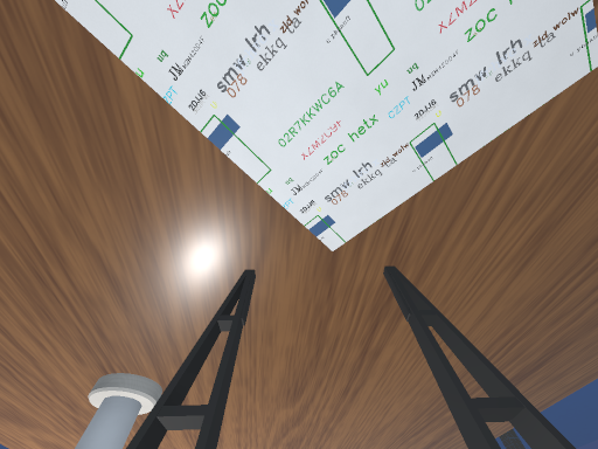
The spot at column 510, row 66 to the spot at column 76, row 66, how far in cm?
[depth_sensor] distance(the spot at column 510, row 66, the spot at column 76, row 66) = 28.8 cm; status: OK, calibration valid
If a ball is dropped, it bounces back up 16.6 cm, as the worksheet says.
28.8 cm
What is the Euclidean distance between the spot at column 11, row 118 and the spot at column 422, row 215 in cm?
33.4 cm
